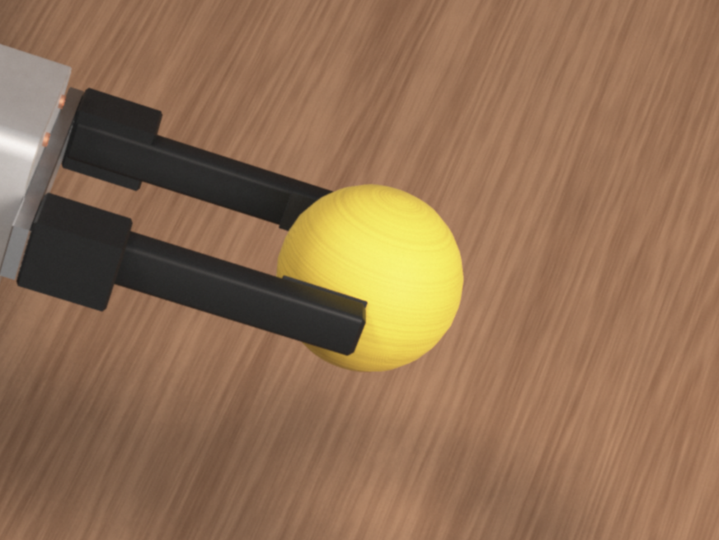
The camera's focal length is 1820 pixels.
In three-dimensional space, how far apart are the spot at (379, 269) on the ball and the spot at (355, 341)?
2.7cm
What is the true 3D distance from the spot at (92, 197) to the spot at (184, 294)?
41.4cm
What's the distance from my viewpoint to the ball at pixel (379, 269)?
61.5cm
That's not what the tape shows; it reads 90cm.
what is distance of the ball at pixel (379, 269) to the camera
90cm
